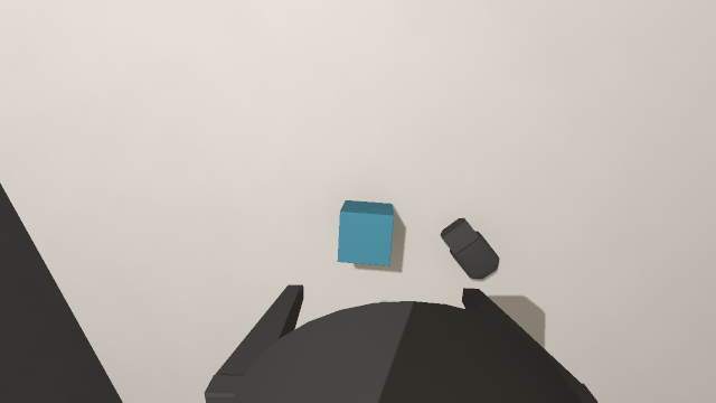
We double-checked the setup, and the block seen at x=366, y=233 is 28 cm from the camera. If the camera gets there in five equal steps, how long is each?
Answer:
It works out to 5.6 cm.
